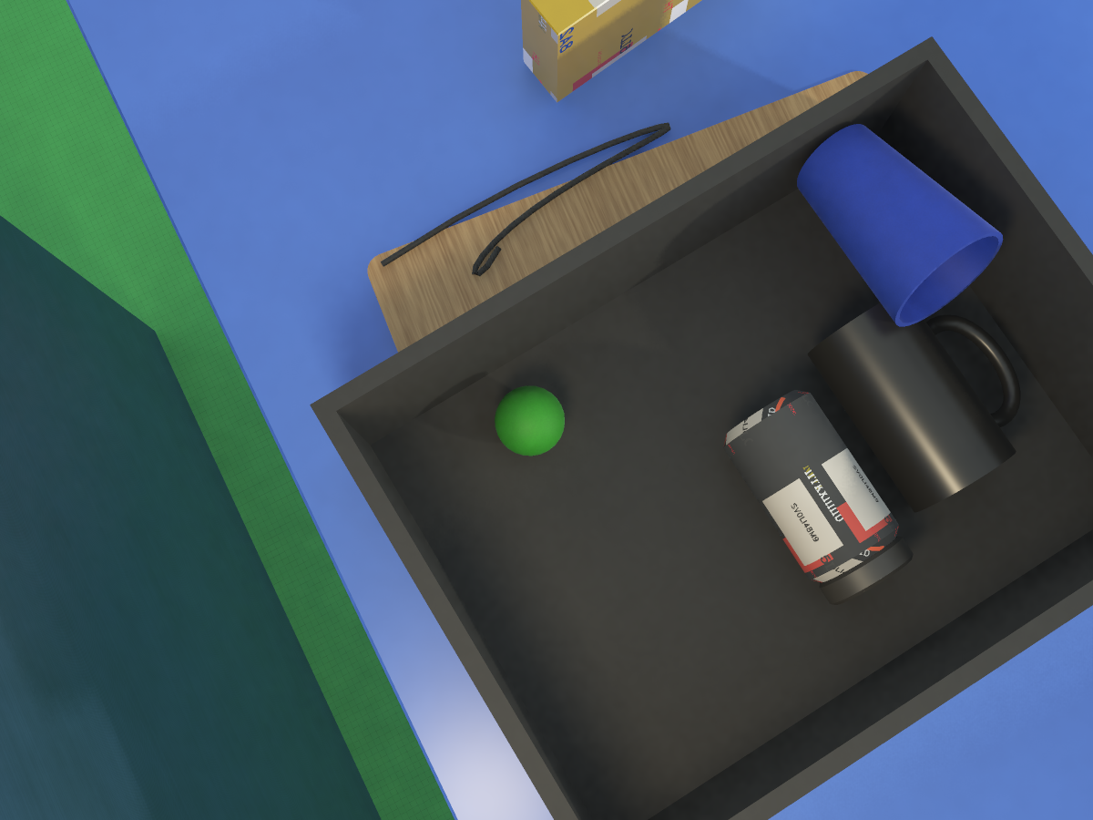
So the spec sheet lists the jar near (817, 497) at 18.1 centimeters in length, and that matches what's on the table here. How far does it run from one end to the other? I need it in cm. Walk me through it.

Actual size = 18.1 cm (your figure)
There's nothing to calculate: the length is 18.1 cm.
